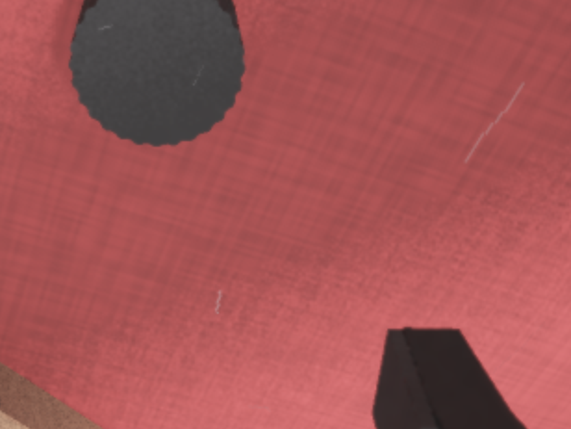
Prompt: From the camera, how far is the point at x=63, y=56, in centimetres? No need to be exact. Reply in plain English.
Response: The depth is 21 centimeters.

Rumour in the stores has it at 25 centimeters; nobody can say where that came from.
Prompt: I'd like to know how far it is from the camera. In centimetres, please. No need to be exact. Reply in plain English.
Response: I'd estimate 21 centimeters.

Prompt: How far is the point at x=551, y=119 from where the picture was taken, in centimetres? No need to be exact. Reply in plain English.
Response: Depth: 24 centimeters.

